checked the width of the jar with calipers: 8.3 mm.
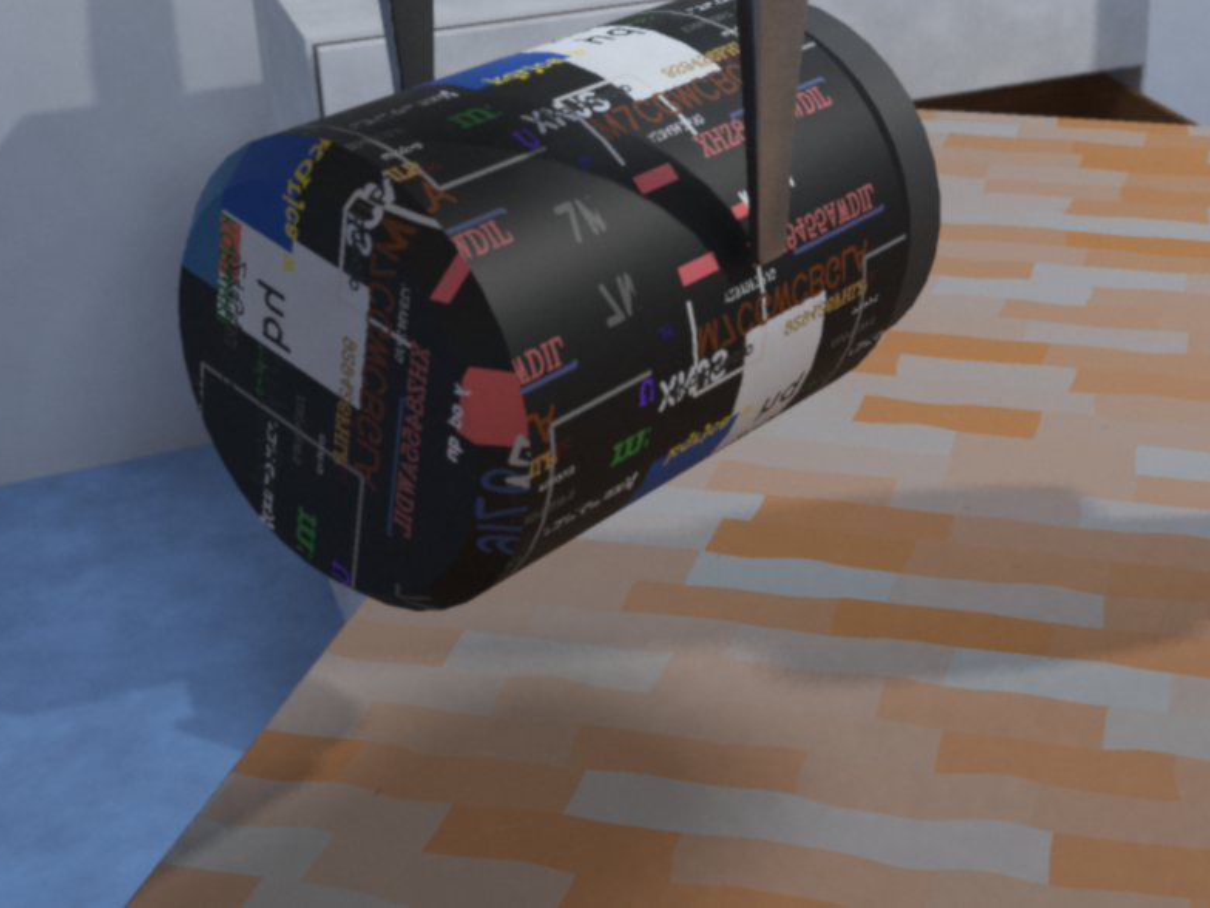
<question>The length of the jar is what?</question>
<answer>15 centimeters</answer>
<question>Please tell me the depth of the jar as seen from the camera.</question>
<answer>33.2 centimeters</answer>
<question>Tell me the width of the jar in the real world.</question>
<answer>It looks closer to 8.3 centimeters, so I'd double-check that 8.3 mm.</answer>
